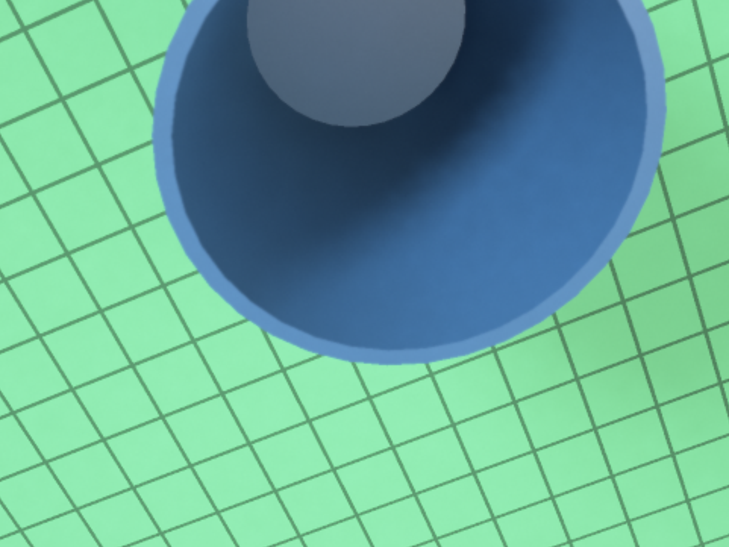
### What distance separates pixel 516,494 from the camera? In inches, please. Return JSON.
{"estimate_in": 12.2}

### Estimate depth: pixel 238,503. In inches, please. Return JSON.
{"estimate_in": 11.9}

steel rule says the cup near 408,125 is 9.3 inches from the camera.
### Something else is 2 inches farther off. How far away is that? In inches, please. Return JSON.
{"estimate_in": 11.3}

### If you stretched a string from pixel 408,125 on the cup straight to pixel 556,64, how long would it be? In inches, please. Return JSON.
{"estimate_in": 2.1}

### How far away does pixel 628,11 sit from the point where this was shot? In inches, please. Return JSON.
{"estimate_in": 6}

